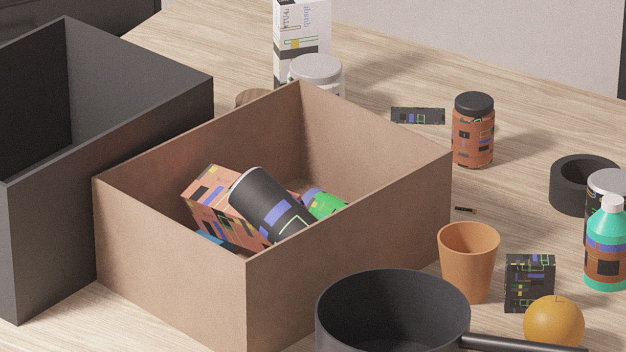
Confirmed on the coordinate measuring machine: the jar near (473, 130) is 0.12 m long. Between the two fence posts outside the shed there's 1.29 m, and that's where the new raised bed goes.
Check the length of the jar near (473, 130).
0.12 m

